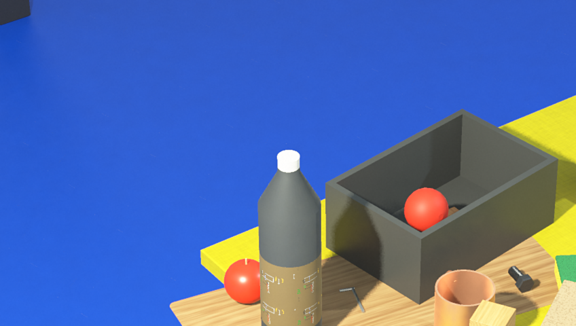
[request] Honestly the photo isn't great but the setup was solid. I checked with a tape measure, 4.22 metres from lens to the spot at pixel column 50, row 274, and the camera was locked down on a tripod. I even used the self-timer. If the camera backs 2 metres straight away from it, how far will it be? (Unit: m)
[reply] 6.22 metres
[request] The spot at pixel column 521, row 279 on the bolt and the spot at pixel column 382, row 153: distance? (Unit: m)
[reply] 0.3 metres
